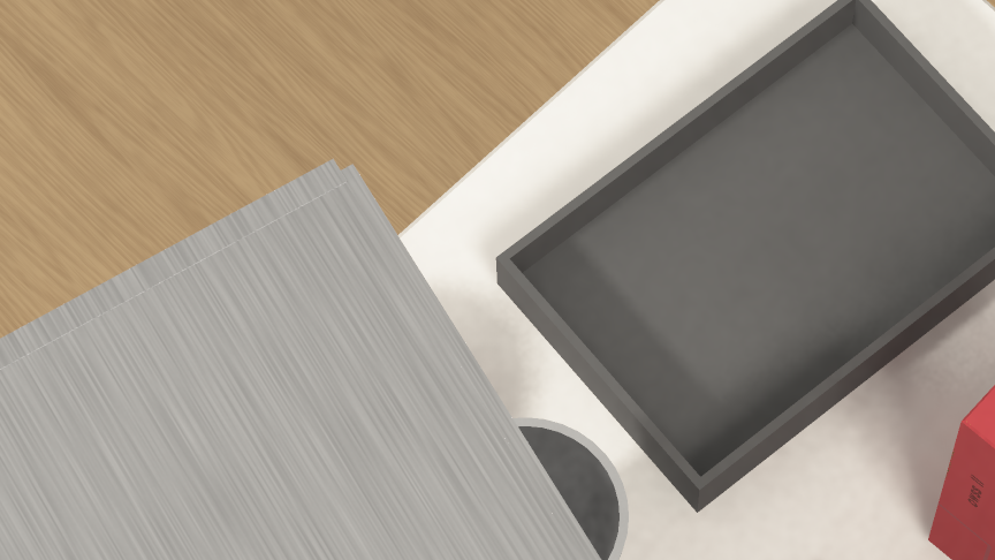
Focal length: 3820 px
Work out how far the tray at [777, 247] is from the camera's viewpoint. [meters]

1.36

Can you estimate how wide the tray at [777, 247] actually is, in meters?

0.11

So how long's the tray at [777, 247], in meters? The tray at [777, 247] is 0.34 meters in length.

0.34

